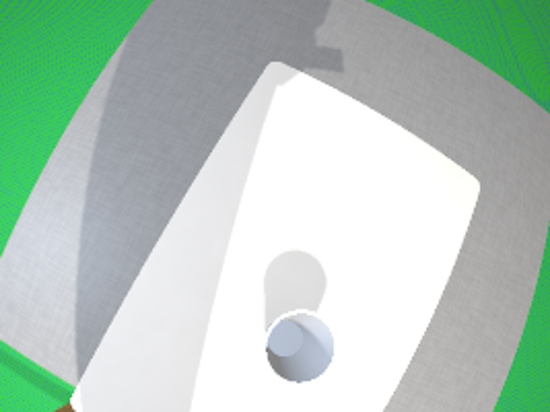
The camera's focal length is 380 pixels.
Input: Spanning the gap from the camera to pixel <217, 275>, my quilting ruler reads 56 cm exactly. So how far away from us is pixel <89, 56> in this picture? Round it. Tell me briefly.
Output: That's 169 cm.
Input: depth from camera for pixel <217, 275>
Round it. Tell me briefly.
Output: The camera is 56 cm from pixel <217, 275>.
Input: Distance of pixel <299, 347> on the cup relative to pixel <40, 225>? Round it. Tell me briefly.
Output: I get 47 cm.
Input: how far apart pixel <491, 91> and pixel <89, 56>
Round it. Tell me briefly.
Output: Straight line: 176 cm.
